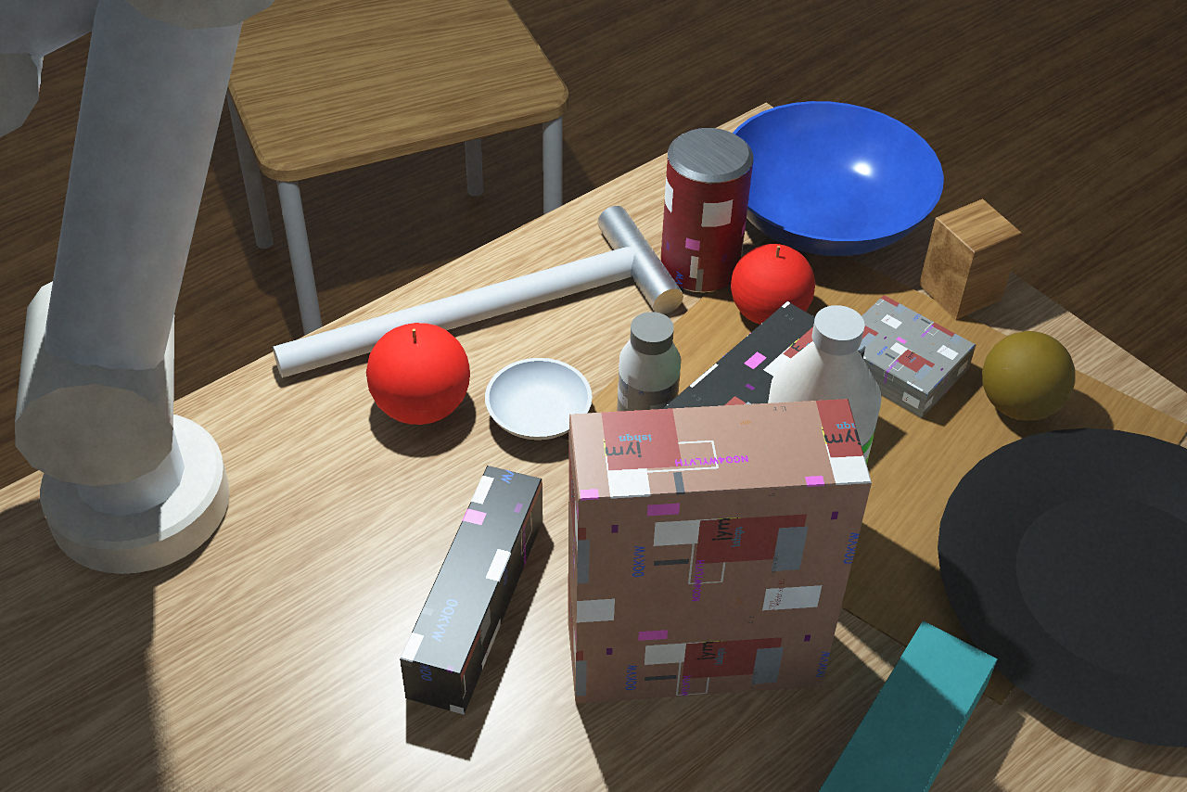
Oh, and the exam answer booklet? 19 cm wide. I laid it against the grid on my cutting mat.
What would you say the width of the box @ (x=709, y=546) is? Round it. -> approximately 16 cm
